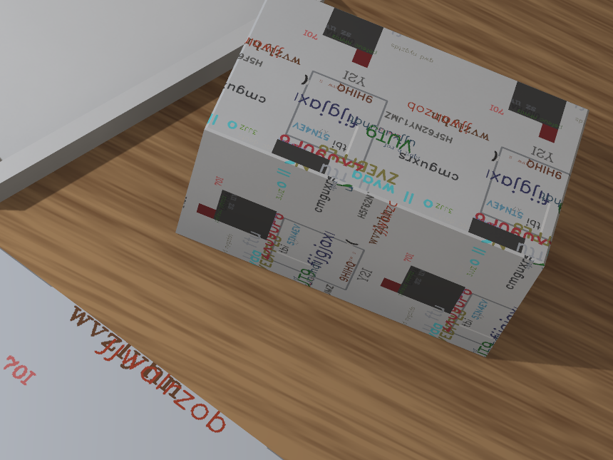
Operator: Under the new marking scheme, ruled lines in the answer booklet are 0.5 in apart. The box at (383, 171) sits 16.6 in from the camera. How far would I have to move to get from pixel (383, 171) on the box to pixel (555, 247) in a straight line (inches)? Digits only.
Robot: 3.4
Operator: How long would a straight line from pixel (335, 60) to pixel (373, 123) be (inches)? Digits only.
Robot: 0.9
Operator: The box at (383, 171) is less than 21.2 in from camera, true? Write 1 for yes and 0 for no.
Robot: 1
